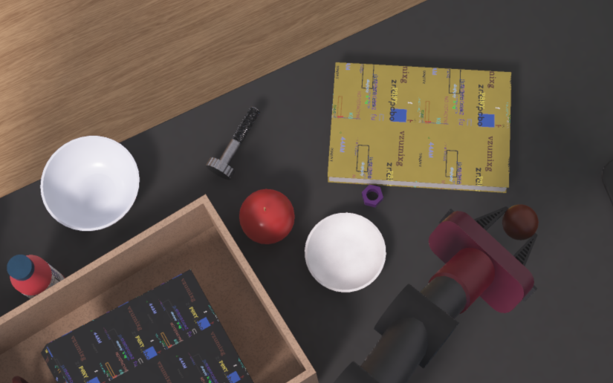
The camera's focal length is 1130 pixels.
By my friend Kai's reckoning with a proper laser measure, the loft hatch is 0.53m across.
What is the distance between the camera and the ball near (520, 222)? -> 1.32m
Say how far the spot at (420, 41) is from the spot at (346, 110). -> 0.16m
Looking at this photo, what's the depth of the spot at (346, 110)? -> 1.53m
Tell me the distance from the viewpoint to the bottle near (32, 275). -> 1.37m
